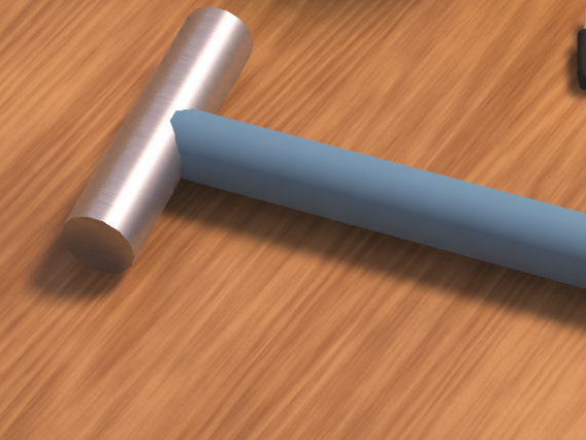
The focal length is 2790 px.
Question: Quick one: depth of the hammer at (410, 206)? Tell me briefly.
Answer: I'd say 94.6cm.

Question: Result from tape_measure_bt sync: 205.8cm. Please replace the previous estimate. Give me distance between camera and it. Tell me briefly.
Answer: 205.8cm, going by the figure you gave.

